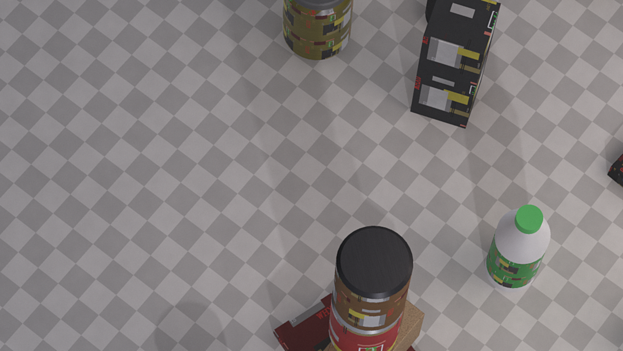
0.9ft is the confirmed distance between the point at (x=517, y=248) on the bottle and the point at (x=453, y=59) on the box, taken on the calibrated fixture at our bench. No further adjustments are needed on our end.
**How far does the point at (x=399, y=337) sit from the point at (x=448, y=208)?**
I get 0.9ft.

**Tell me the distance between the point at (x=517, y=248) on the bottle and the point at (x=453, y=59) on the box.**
Straight line: 0.9ft.

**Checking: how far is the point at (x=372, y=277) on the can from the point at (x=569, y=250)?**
Straight line: 1.9ft.

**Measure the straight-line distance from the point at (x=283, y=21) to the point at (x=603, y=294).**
2ft

